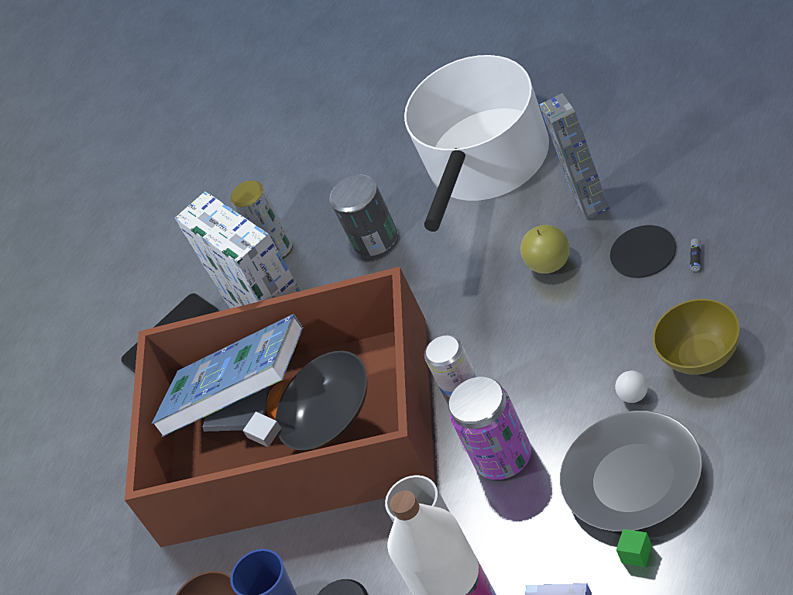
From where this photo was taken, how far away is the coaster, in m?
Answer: 2.61 meters
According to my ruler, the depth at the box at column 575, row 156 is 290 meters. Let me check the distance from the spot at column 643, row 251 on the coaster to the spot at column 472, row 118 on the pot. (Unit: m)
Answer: 0.43 meters
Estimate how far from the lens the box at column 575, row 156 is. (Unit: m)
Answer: It looks closer to 2.59 meters, so I'd double-check that 290 meters.
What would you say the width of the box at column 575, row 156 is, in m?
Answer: 0.04 meters
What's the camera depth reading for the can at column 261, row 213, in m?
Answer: 2.76 meters
